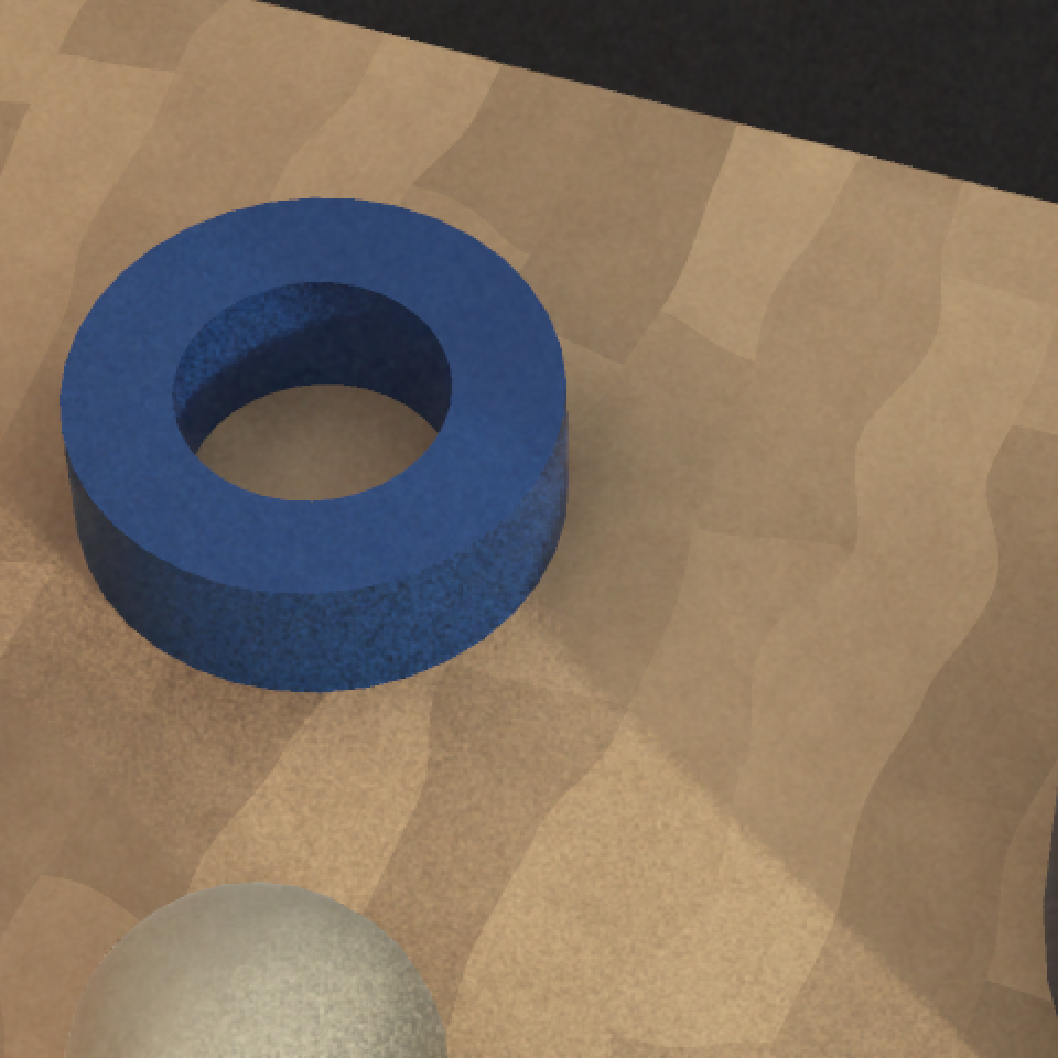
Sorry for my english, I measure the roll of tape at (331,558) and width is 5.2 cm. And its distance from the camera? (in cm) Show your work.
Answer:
Physical span ≈ 5.2 cm (from the question)
Opposite edges: (66, 453), (564, 436)
Span in pixels = √((564 − 66)² + (453 − 436)²) = 498 px
Focal length ≈ 4890 px
Depth = focal length × physical span / span in pixels = 4890 × 5.2 / 498 = 51.1 cm
